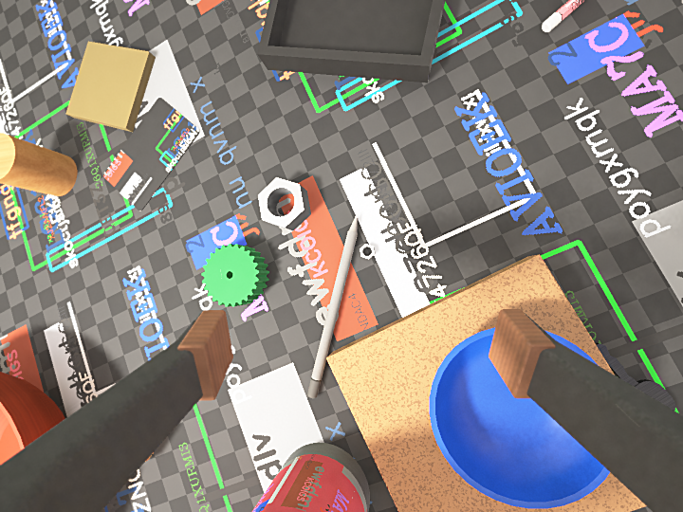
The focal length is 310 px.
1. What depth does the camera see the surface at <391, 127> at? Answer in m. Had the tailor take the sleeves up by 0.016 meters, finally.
Looks like 0.225 meters.
